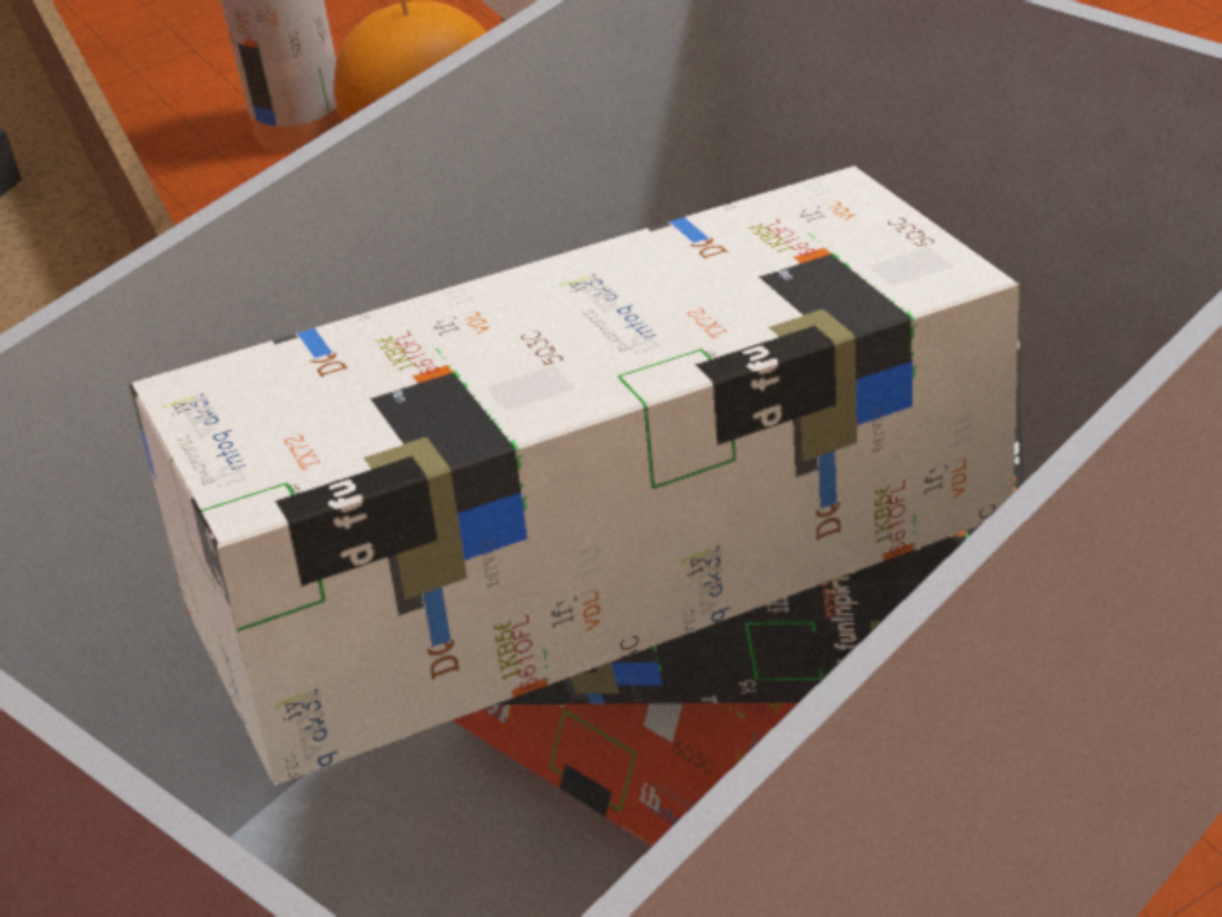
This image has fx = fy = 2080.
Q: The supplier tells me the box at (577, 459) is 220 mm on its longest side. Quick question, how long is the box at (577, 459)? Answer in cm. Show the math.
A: Physical span = 22.0 cm (given)
So the length is 22.0 cm.
